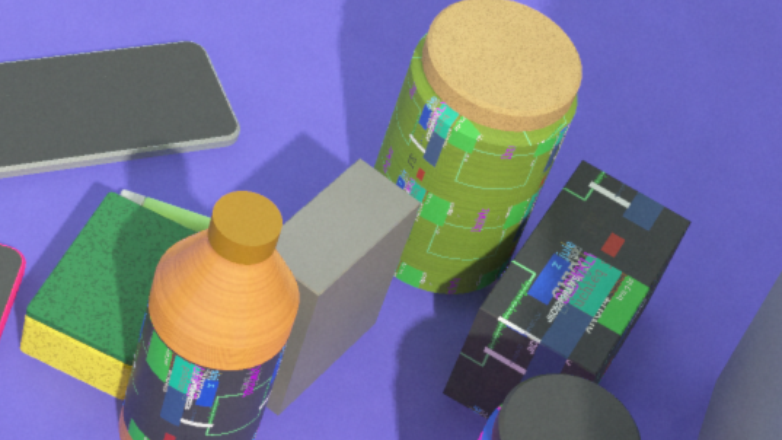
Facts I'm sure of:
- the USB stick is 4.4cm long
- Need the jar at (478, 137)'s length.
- 15.7cm
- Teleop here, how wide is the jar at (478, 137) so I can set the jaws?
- 8.2cm
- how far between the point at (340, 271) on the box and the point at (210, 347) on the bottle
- 8.8cm
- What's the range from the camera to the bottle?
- 96.1cm
